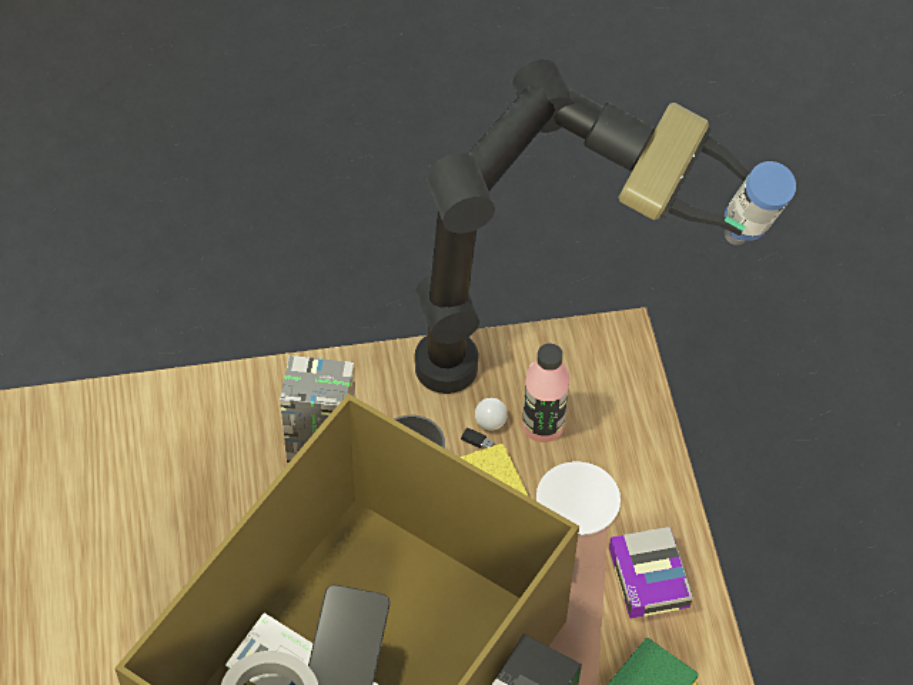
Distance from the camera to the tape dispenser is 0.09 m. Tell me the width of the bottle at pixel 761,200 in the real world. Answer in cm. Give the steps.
Distance from the camera ≈ 217.9 cm
Edge pixels: (739, 190), (775, 218)
Apparent span = √((775 − 739)² + (218 − 190)²) = 46 px
Focal length ≈ 1830 px
Real span = distance from the camera × apparent span / focal length = 217.9 × 46 / 1830 = 5.5 cm
